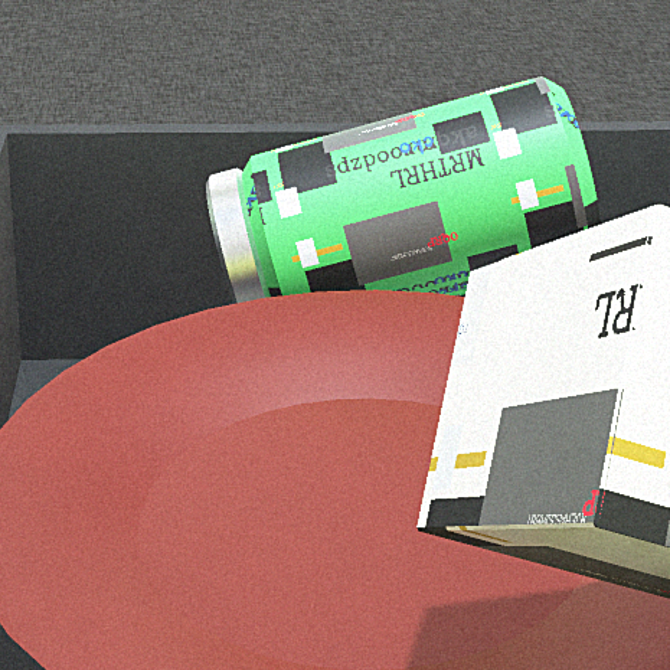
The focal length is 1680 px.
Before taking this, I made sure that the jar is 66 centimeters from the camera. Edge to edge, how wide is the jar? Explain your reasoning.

Distance from the camera: about 66.0 cm, as given
Opposite edges: (379, 122), (426, 291)
Size in pixels = sqrt((426 - 379)^2 + (291 - 122)^2) = 175 px
Real size = distance from the camera * size in pixels / focal length = 66.0 * 175 / 1680 = 6.9 cm
